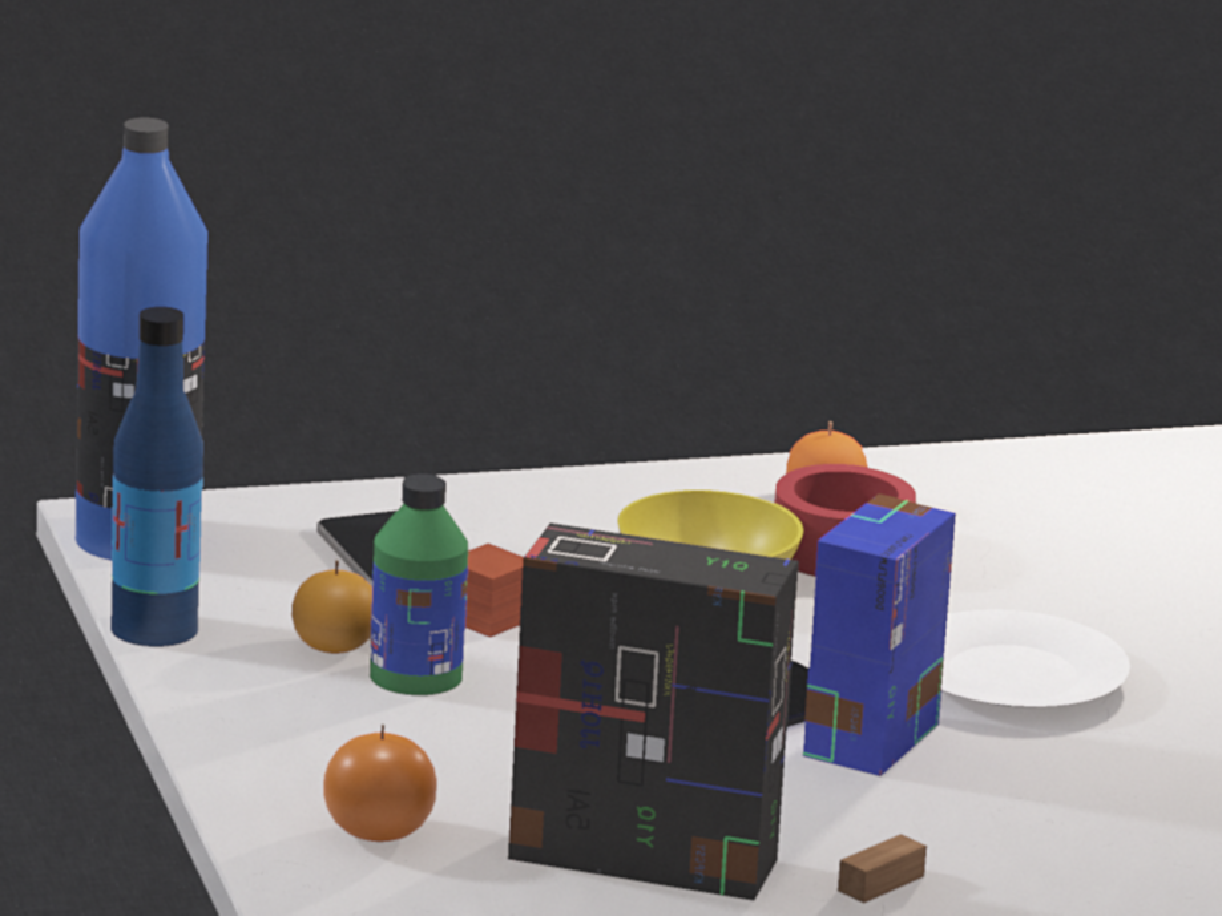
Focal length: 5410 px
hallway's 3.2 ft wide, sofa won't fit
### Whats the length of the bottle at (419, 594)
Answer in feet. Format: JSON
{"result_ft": 0.5}

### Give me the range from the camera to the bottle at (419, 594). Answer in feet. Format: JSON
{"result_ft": 11.8}

